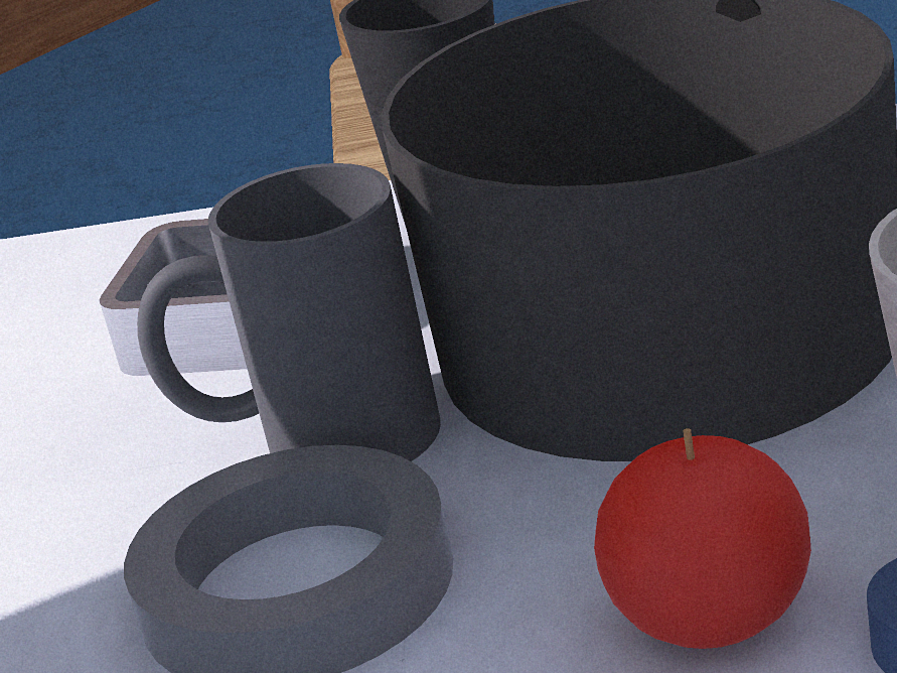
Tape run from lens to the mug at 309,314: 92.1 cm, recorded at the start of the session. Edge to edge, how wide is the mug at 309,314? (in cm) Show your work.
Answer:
Depth = 92.1 cm (as stated)
Edges: (143, 359), (413, 301)
Span in the image = sqrt((413 - 143)^2 + (359 - 301)^2) = 276 px
Focal length ≈ 1960 px
Real span = depth * span in the image / focal length = 92.1 * 276 / 1960 = 13.0 cm
